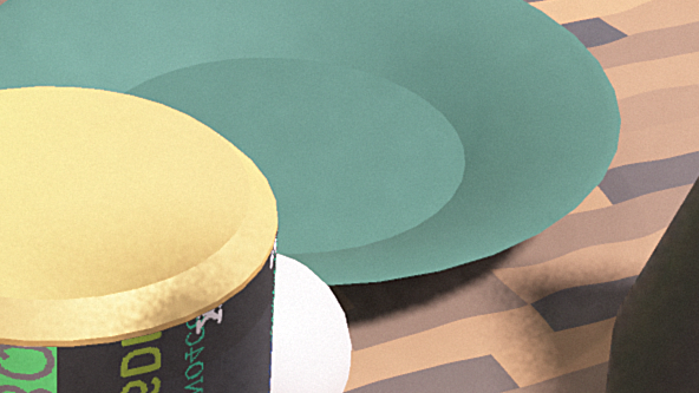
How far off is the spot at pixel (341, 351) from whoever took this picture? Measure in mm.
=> Roughly 551 mm
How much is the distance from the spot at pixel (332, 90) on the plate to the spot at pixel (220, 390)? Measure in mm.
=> Roughly 275 mm
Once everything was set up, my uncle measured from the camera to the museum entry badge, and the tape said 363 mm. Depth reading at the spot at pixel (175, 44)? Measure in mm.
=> Roughly 687 mm
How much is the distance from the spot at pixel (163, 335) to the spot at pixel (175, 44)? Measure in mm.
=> Roughly 298 mm
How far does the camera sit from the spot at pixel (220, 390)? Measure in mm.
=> Roughly 408 mm
